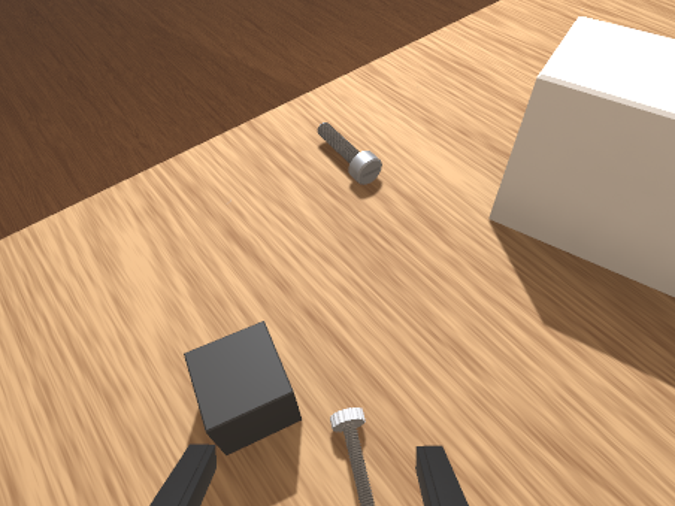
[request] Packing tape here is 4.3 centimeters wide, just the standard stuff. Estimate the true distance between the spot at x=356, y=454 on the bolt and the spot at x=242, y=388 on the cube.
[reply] Approximately 5.3 centimeters
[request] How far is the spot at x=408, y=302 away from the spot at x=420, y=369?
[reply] Approximately 3.6 centimeters
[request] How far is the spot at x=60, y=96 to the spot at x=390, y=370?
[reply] Approximately 184.7 centimeters
